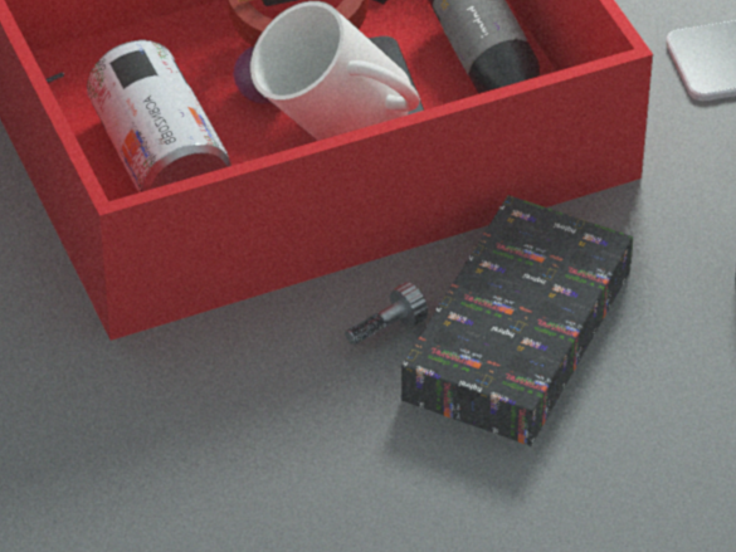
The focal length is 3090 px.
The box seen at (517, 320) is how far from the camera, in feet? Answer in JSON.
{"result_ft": 6.7}
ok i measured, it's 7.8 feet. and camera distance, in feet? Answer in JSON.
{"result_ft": 7.8}
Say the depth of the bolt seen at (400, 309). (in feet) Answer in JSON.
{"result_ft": 7.9}
